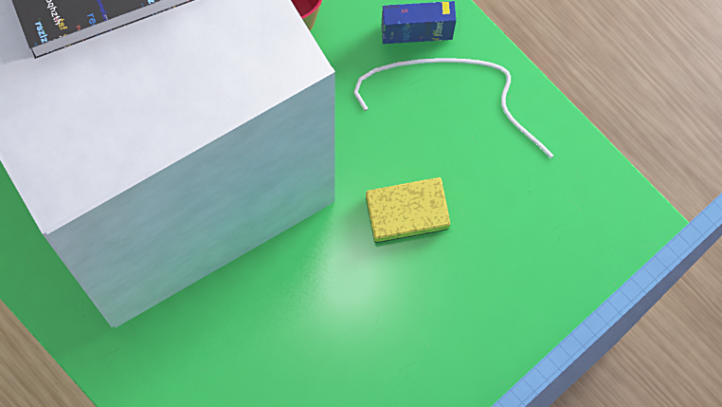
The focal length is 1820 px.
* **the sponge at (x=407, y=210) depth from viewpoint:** 2.2m
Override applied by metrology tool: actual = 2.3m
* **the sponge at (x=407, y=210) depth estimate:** 2.3m
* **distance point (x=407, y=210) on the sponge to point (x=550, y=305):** 0.2m
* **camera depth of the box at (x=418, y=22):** 2.3m
